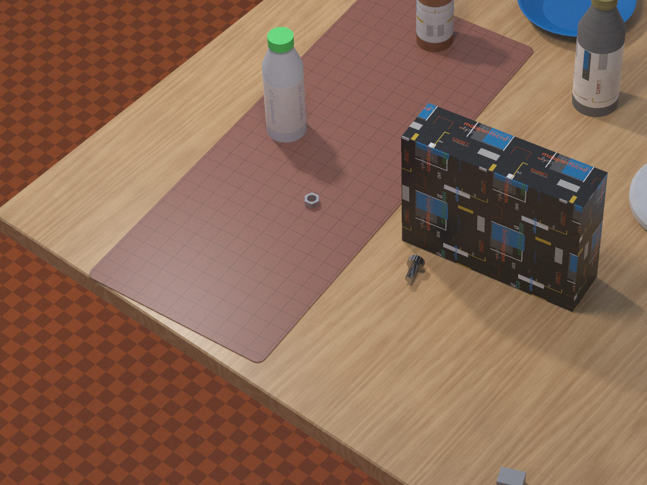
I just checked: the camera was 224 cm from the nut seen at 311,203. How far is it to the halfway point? 112 cm
